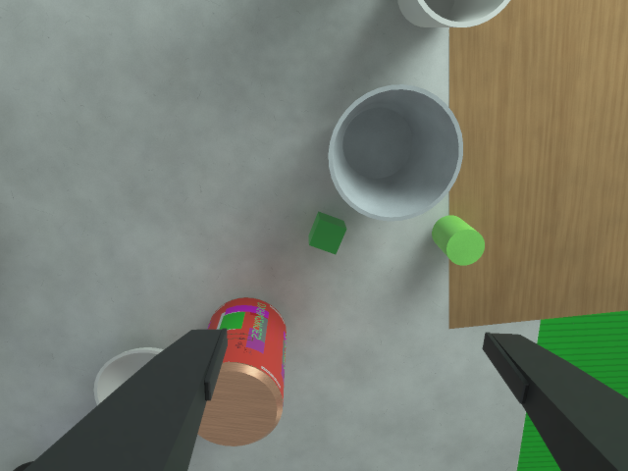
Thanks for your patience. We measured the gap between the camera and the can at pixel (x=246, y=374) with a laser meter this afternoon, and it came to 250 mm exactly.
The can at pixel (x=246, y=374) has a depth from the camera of 250 mm.
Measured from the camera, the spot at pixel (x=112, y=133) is 292 mm away.
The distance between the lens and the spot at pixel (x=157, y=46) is 277 mm.
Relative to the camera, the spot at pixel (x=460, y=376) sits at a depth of 363 mm.
